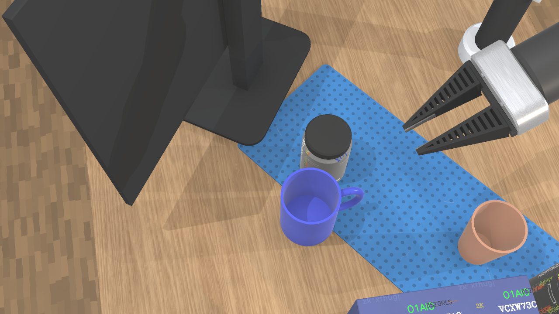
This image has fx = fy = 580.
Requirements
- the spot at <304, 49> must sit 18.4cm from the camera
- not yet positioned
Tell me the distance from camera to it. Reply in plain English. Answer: It's roughly 91.1cm from the lens.
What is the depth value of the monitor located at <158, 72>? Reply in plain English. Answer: Estimated at 61.9cm.
